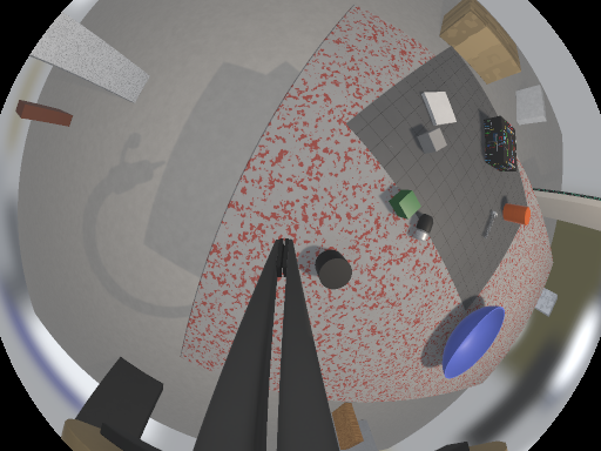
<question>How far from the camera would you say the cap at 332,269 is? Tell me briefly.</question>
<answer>8.1 inches.</answer>
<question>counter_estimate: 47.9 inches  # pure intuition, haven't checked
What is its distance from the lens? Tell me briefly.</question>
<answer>Roughly 8.1 inches from the viewpoint.</answer>
